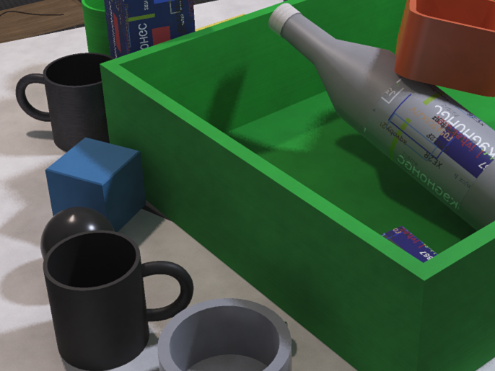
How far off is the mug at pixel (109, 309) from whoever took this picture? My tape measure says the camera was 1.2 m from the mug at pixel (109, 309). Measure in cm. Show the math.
Depth ≈ 120.0 cm (given)
So the depth is 120.0 cm.
